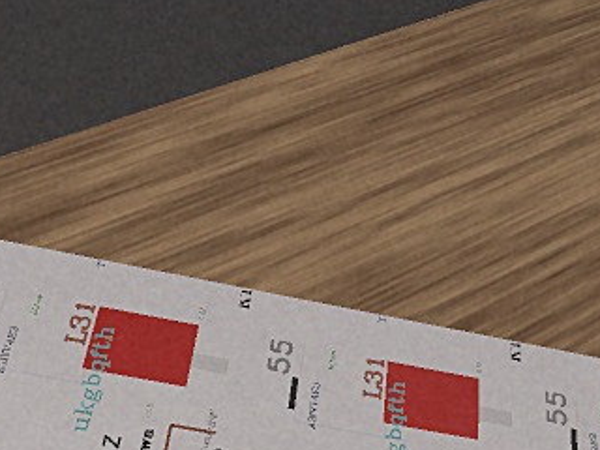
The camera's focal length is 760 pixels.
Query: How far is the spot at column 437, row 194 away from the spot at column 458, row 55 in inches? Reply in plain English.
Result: The spot at column 437, row 194 and the spot at column 458, row 55 are 2.5 in apart.
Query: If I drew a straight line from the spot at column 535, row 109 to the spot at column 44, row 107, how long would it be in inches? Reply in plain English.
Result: A string stretched from the spot at column 535, row 109 to the spot at column 44, row 107 would measure 33.1 in.
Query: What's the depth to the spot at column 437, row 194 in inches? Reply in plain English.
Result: Relative to the camera, the spot at column 437, row 194 sits at a depth of 10 in.
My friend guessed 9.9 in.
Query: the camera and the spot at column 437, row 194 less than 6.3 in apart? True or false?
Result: false
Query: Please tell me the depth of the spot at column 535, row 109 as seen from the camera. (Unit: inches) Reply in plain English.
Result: The distance from the camera to the spot at column 535, row 109 is 11.1 in.
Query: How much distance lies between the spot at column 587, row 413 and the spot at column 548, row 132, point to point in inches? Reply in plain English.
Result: Between the spot at column 587, row 413 and the spot at column 548, row 132, the distance is 4.1 in.
